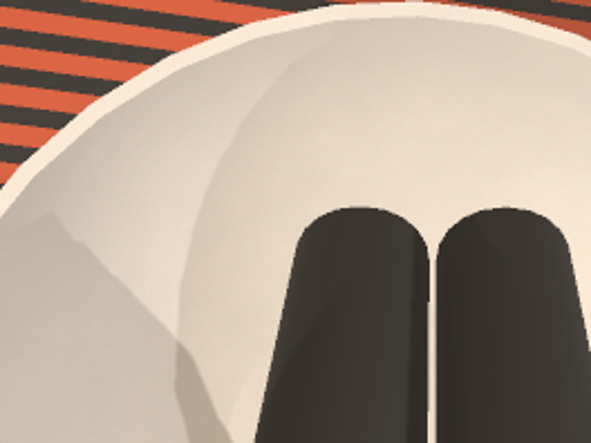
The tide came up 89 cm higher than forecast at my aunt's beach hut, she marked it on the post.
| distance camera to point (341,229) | 9.4 cm. |
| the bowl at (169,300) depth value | 22.6 cm. |
